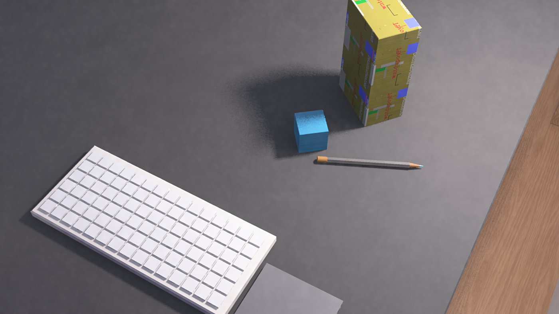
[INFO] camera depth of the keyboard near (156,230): 82 cm
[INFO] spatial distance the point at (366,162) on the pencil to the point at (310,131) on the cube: 9 cm
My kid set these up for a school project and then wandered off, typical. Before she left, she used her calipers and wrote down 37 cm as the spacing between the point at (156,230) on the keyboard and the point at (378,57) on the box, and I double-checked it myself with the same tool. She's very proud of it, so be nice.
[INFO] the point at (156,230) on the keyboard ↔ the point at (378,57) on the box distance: 37 cm
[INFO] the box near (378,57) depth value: 85 cm
